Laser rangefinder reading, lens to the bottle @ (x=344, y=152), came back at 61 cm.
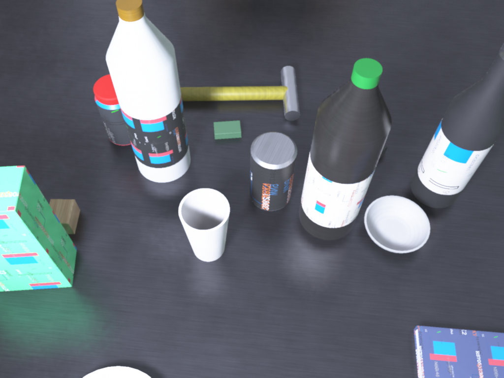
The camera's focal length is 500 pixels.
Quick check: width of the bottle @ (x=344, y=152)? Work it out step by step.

Depth ≈ 61.0 cm (given)
Opposite edges: (313, 136), (377, 161)
Apparent size = √((377 − 313)² + (161 − 136)²) = 69 px
Physical size = depth × apparent size / focal length = 61.0 × 69 / 500 = 8.4 cm
